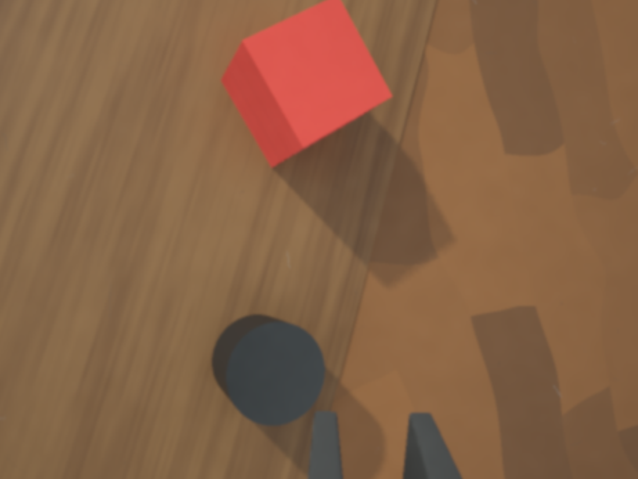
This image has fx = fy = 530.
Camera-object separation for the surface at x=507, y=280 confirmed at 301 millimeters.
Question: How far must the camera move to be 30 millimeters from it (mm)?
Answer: 271 millimeters

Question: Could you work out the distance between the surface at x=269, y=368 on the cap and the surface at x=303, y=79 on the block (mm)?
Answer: about 116 millimeters

